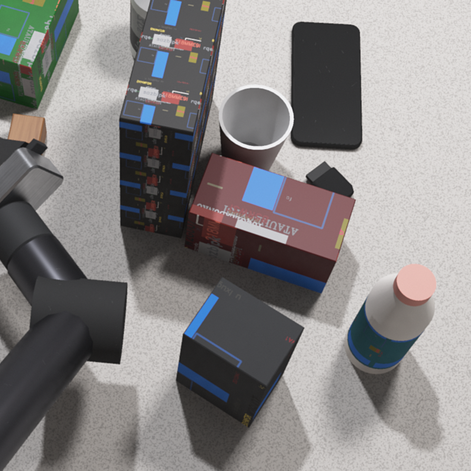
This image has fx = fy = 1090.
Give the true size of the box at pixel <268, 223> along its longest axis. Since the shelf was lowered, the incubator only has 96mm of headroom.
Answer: 132mm
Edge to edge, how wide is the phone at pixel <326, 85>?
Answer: 68mm
